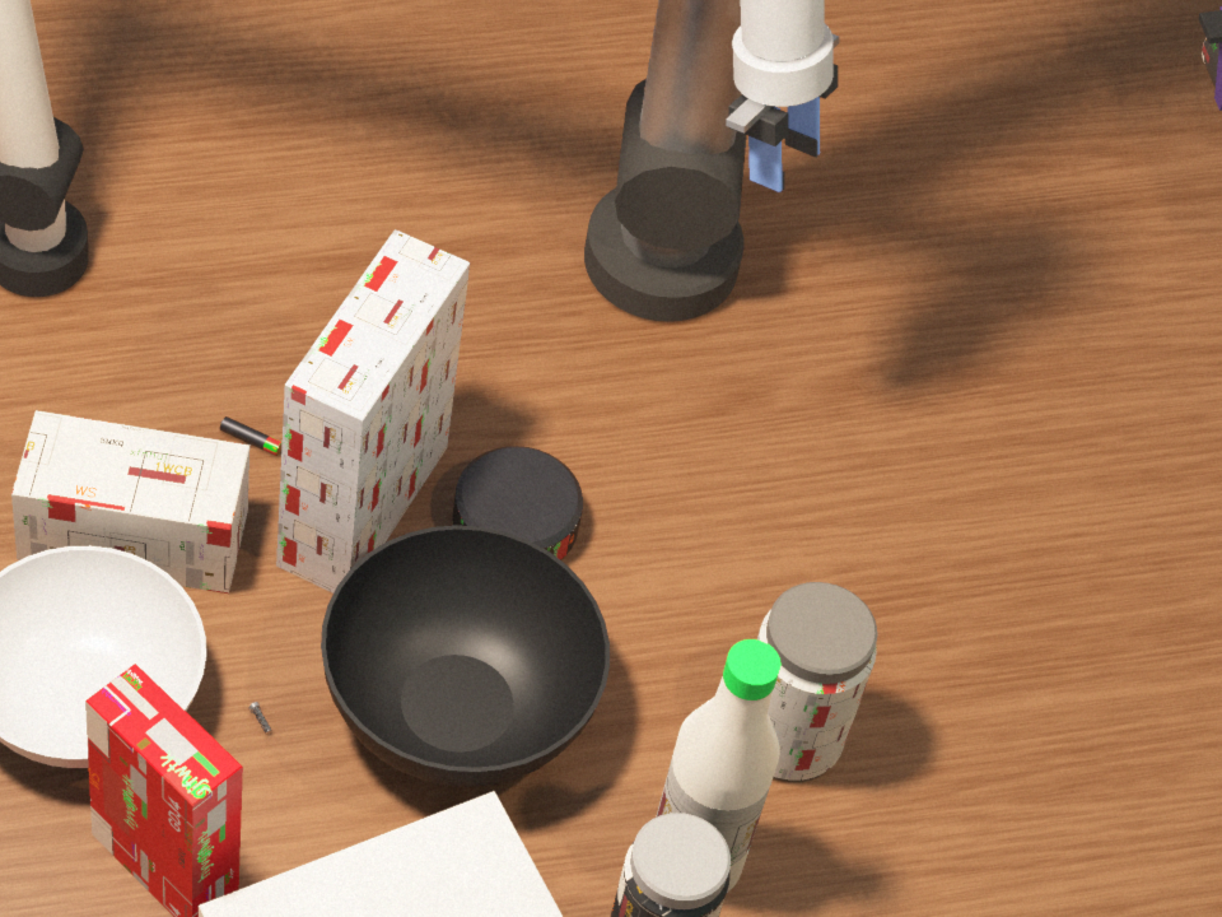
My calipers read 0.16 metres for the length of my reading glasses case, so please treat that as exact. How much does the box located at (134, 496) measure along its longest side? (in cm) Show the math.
Depth ≈ 186.1 cm
Opposite edges: (16, 483), (245, 520)
Span in pixels = sqrt((245 - 16)^2 + (520 - 483)^2) = 232 px
Focal length ≈ 2910 px
Physical span = depth * span in pixels / focal length = 186.1 * 232 / 2910 = 14.8 cm
